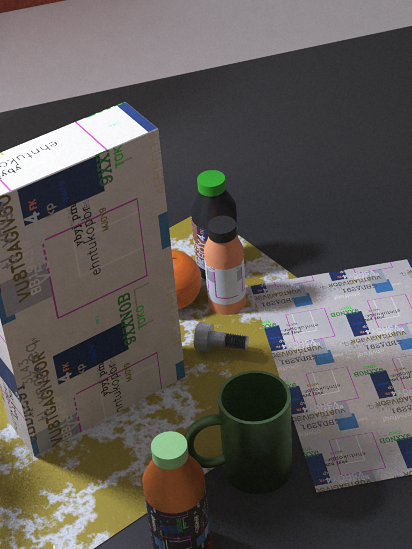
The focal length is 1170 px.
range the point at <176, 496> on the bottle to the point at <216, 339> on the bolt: 28 cm.
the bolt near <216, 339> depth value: 122.2 cm.
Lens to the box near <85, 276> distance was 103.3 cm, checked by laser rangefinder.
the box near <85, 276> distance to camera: 103.3 cm.
